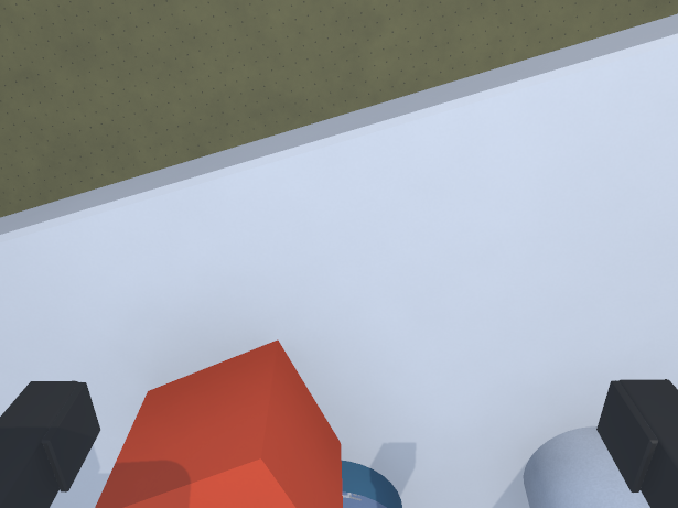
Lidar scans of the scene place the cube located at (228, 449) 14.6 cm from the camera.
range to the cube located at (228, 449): 14.6 cm
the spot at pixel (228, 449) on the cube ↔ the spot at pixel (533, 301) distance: 10.8 cm
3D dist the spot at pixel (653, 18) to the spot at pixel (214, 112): 64.9 cm
